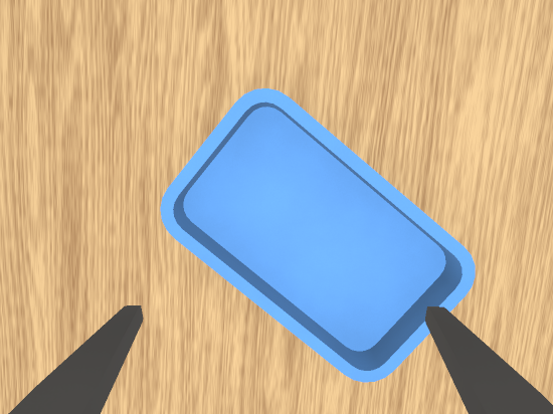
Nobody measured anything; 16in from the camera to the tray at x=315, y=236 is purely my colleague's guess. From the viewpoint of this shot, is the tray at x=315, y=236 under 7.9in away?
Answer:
No.
